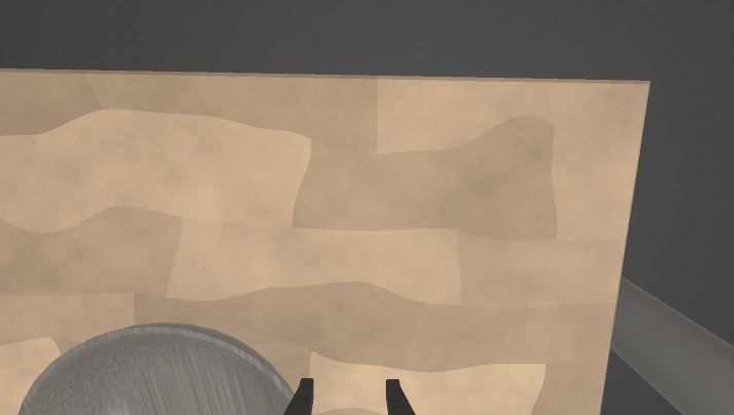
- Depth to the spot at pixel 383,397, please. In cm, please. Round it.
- around 28 cm
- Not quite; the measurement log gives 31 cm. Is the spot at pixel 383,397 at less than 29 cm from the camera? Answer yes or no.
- no
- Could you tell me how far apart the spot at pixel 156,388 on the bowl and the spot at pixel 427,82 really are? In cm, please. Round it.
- around 27 cm
